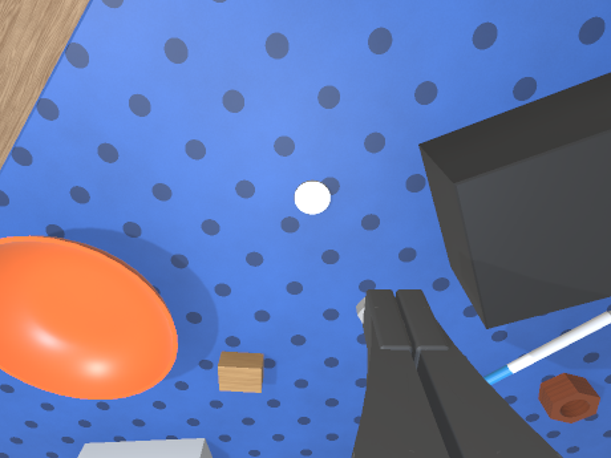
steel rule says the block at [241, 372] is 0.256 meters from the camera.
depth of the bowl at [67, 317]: 0.246 meters
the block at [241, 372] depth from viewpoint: 0.256 meters
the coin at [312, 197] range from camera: 0.202 meters
